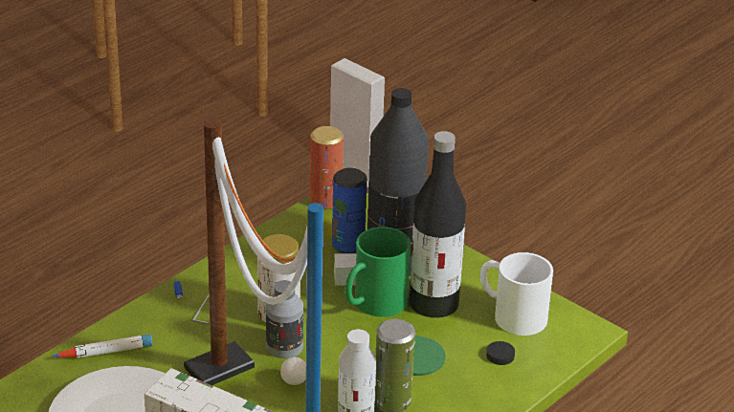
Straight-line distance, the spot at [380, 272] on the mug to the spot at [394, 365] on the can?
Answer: 0.22 meters.
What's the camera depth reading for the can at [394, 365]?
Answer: 2.33 meters.
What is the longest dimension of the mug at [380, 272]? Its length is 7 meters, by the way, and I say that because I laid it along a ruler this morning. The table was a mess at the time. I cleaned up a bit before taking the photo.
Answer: About 0.13 meters, going by the photo. Is 7 meters a typo?
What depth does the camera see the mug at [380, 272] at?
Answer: 2.51 meters.
